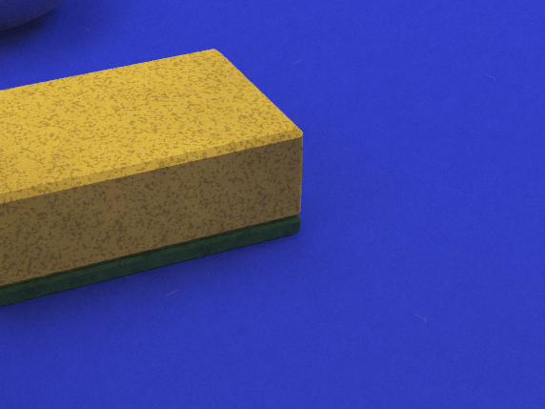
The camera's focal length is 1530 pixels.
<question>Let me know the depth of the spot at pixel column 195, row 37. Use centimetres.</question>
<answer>60.7</answer>
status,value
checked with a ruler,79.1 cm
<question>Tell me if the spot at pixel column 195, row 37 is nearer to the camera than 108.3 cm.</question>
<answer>yes</answer>
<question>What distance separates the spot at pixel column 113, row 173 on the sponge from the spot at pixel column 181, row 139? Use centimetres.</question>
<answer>3.5</answer>
